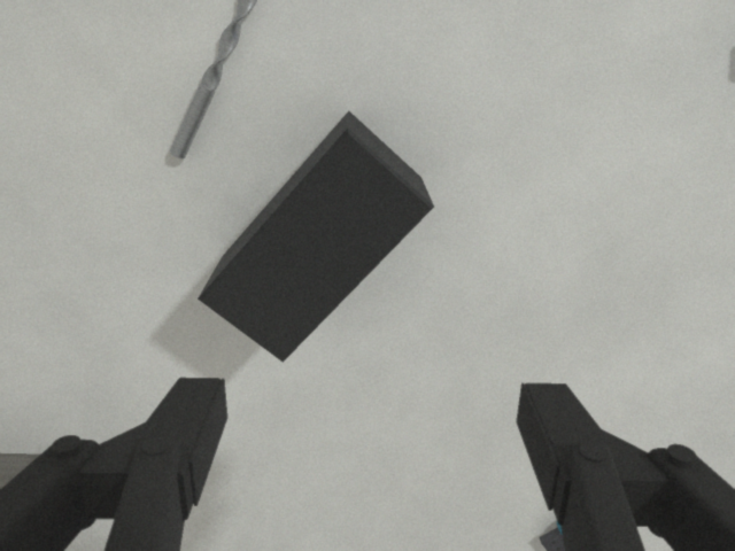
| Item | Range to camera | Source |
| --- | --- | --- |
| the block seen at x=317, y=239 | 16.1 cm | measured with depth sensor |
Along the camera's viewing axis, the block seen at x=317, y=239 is 16.1 cm out.
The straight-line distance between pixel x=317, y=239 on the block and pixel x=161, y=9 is 8 cm.
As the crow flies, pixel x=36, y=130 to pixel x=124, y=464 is 14.3 cm.
